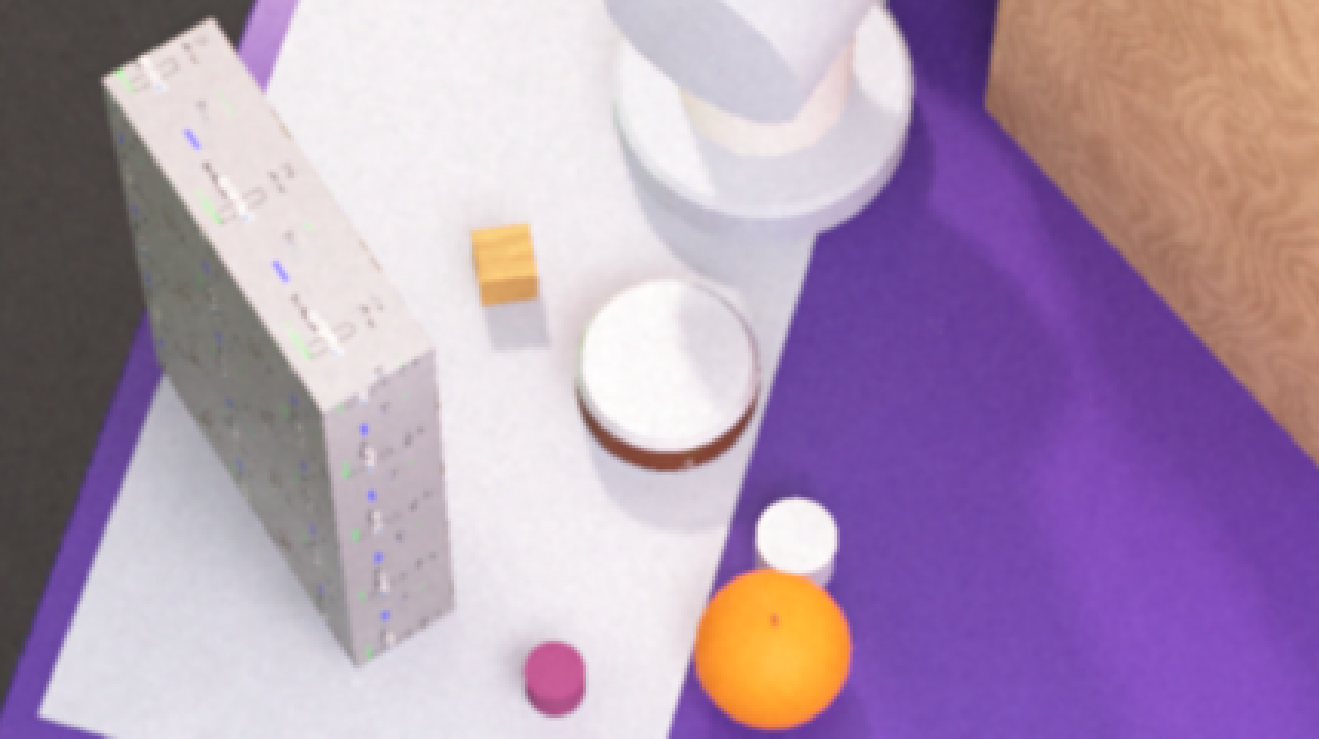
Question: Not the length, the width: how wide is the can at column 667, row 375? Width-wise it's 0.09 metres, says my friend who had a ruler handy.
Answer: 0.09 metres.

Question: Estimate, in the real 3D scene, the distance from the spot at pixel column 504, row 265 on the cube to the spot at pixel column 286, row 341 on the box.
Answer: About 0.34 metres.

